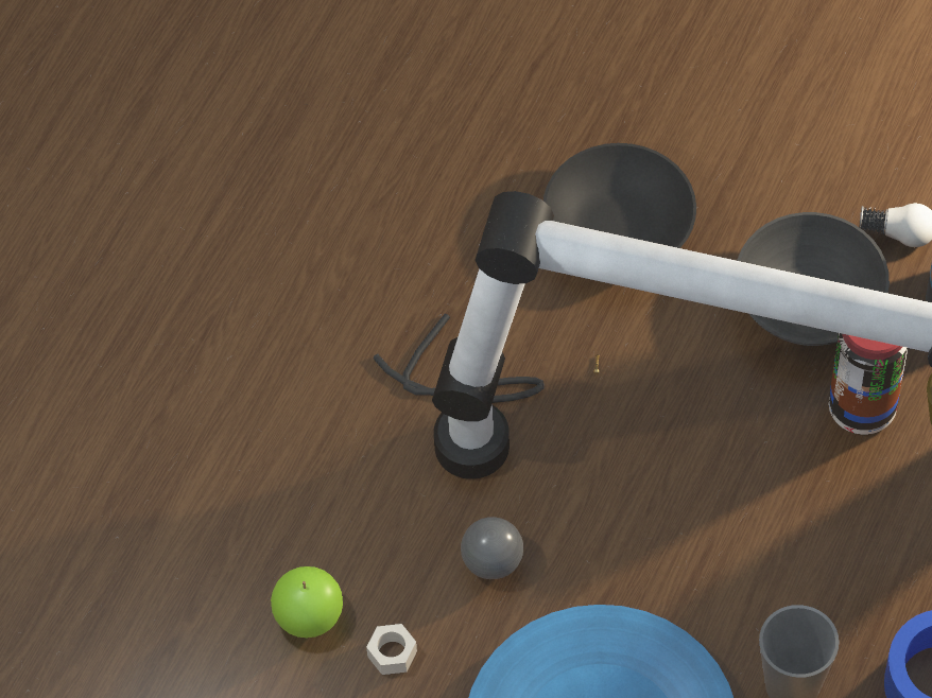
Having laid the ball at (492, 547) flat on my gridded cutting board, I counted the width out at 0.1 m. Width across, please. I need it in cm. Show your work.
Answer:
Actual size = 10.0 cm (your figure)
No estimate is needed, so the answer is 10.0 cm.
